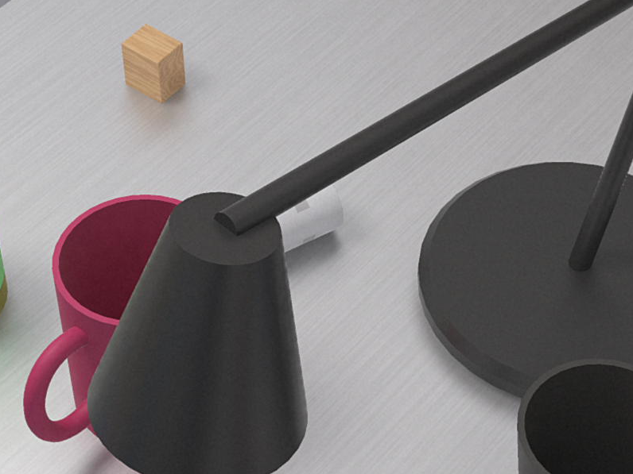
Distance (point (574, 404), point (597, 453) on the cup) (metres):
0.035
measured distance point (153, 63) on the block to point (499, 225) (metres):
0.215
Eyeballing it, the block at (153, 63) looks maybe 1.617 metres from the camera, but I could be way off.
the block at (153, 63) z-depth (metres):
0.979
